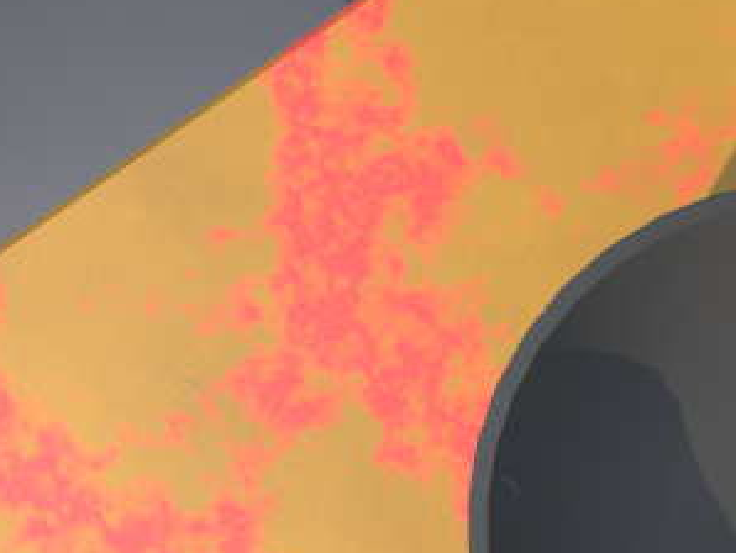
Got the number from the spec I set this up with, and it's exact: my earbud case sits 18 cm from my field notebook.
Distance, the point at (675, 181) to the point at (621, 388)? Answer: Going straight from the point at (675, 181) to the point at (621, 388) covers 3.7 cm.
